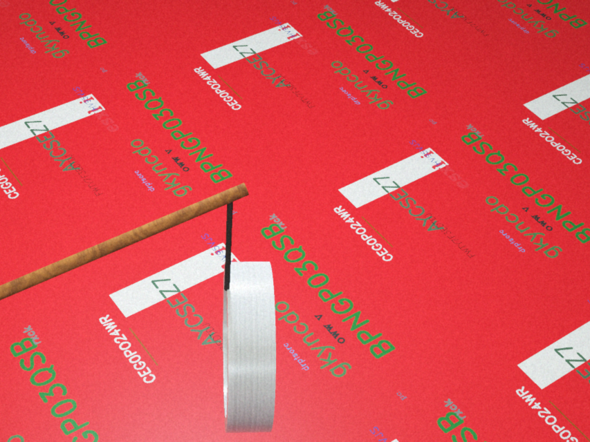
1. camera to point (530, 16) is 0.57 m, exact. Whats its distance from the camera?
0.57 m
